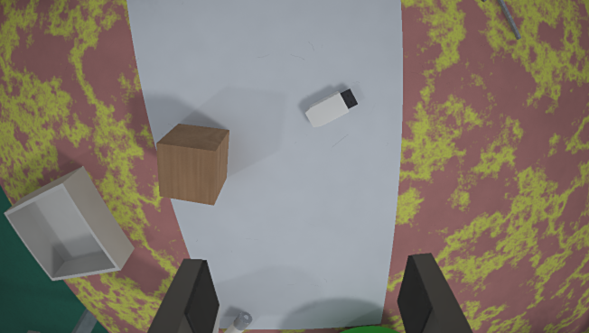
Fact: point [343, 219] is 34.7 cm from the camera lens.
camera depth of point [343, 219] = 34.7 cm
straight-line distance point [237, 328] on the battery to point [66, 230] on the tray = 29.4 cm
